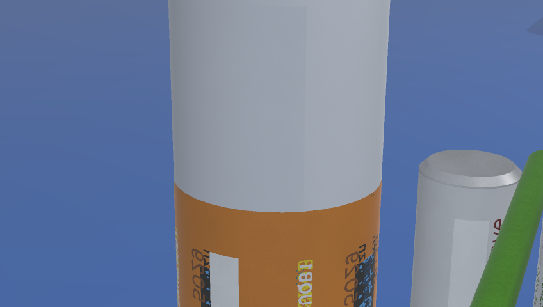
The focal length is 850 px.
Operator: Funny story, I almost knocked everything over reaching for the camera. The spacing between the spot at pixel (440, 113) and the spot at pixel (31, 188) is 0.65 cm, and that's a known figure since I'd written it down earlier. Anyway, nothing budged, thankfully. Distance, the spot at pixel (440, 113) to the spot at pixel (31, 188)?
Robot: I think there's been a mix-up: it looks like 51 cm, not 0.65 cm.
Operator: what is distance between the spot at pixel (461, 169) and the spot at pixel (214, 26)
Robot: Around 18.3 cm.
